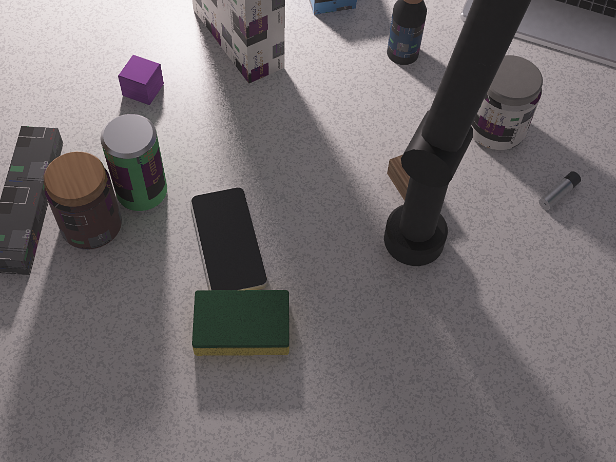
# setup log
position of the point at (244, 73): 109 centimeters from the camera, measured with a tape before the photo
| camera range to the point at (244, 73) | 109 centimeters |
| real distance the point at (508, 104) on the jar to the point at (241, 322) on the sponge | 39 centimeters |
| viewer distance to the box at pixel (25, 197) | 96 centimeters |
